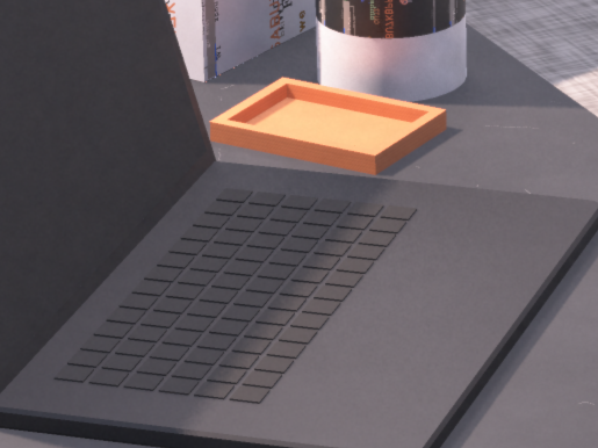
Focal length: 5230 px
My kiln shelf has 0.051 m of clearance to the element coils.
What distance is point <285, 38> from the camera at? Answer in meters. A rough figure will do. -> about 3.1 m
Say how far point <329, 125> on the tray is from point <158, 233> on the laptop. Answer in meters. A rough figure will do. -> about 0.2 m
